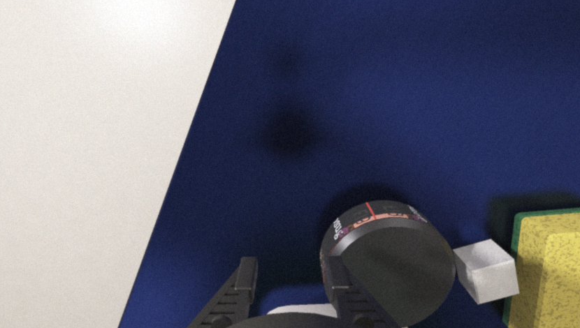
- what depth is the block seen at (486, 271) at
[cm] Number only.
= 21.4
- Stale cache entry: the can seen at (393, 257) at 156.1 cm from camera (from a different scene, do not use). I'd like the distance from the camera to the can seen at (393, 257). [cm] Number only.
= 20.3
